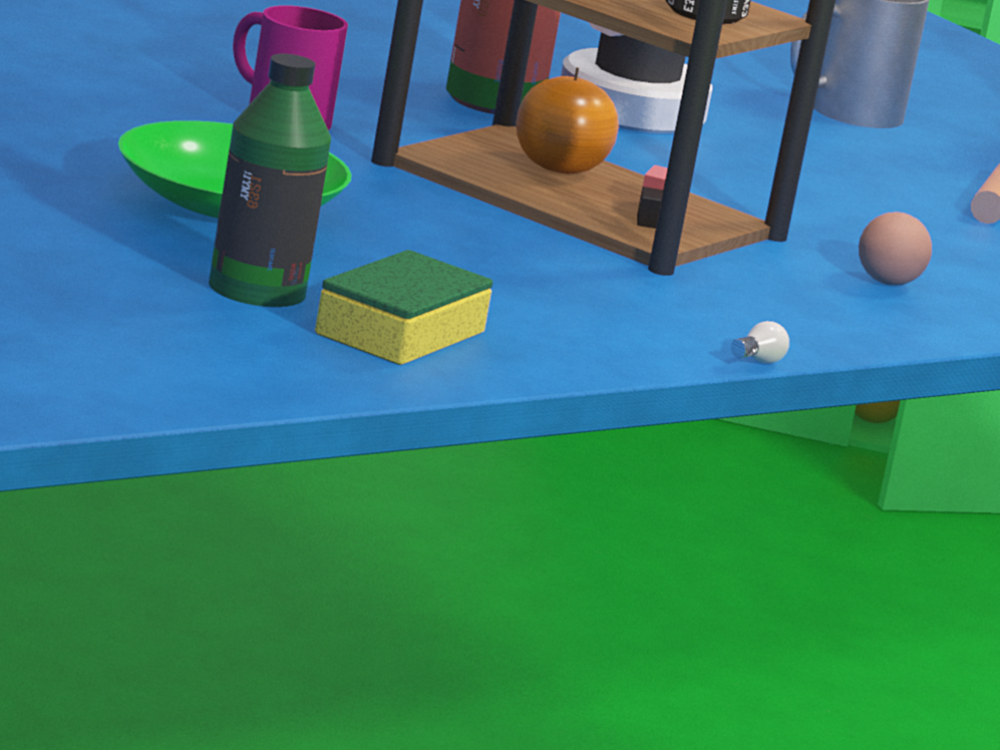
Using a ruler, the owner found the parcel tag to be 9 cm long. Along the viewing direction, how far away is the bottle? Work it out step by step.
True size ≈ 17.0 cm
Edges: (255, 305), (293, 54)
Size in pixels = √((293 − 255)² + (305 − 54)²) = 254 px
Focal length ≈ 3890 px
Depth = focal length × true size / size in pixels = 3890 × 17.0 / 254 = 260.4 cm
